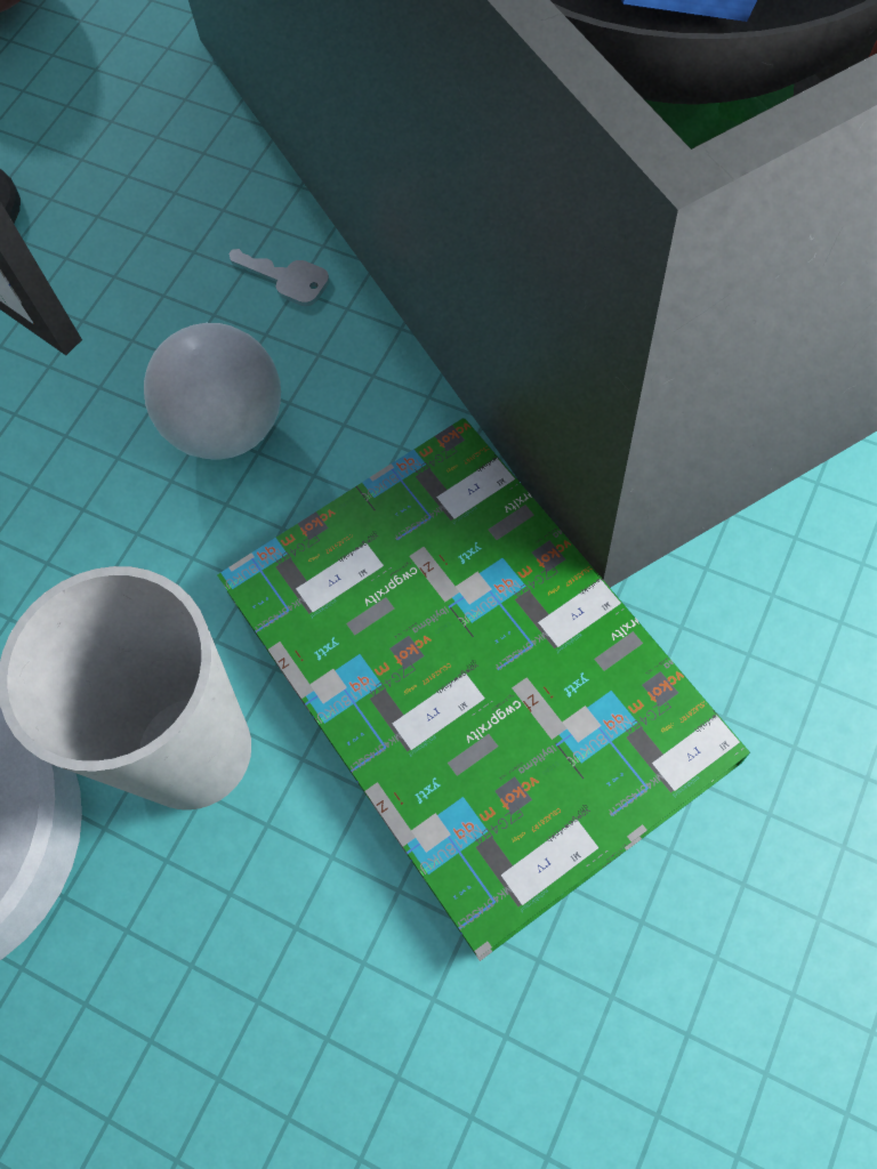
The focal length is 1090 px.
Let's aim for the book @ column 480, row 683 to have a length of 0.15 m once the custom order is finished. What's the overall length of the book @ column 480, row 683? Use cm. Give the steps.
Depth ~ 41.8 cm
Opposite edges: (358, 485), (616, 858)
Size in the image = sqrt((616 - 358)**2 + (858 - 485)**2) = 454 px
Real size = depth * size in the image / focal length = 41.8 * 454 / 1090 = 17.4 cm
